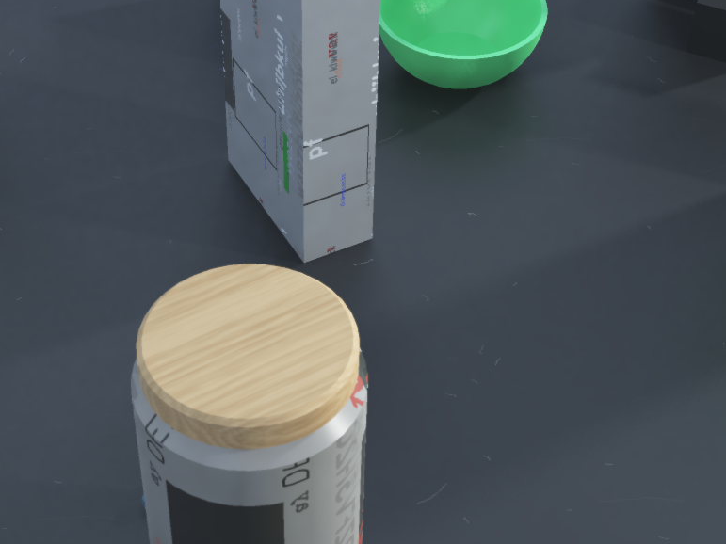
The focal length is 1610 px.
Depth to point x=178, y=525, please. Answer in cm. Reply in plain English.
Point x=178, y=525 has a depth from the camera of 55.6 centimeters.

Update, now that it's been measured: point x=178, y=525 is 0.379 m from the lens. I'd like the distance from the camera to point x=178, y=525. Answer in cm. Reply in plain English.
Point x=178, y=525 sits 37.9 centimeters from the camera.

